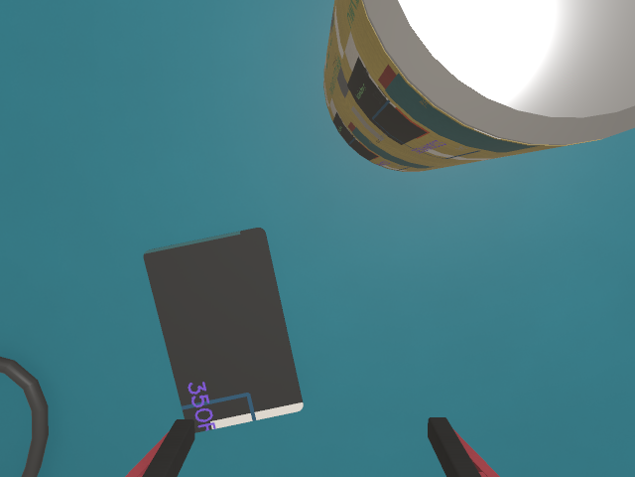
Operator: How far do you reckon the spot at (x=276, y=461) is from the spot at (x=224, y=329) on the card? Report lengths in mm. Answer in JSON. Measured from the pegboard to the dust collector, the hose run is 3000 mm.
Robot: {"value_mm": 67}
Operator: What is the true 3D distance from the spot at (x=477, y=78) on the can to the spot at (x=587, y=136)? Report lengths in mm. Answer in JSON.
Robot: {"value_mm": 24}
